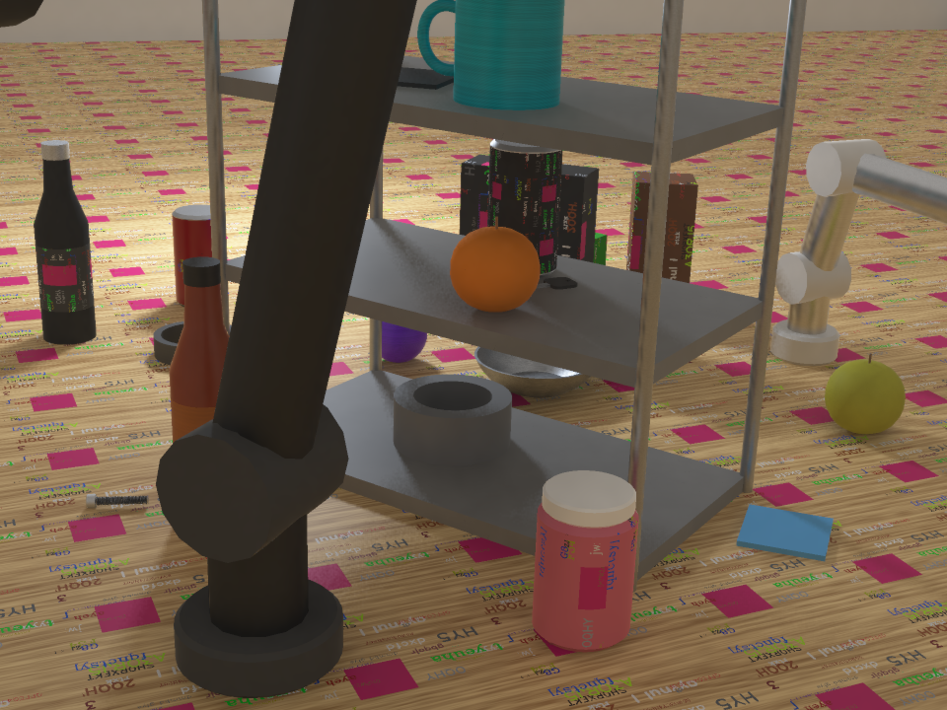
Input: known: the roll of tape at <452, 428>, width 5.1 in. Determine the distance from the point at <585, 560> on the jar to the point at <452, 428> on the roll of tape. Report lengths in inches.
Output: A string stretched from the point at <585, 560> on the jar to the point at <452, 428> on the roll of tape would measure 14.4 in.
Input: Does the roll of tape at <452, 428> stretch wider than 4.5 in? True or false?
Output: true
